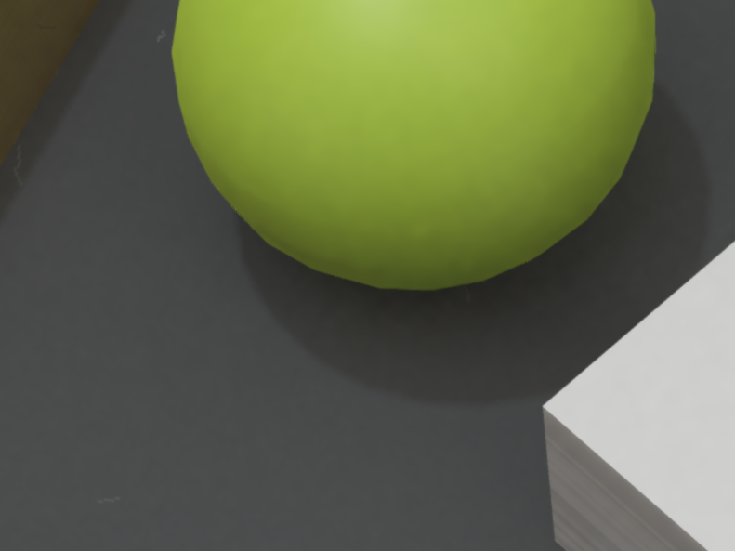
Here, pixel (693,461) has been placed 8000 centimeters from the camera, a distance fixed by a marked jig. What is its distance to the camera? 8000 centimeters can't be right. It looks like about 40.3 centimeters.
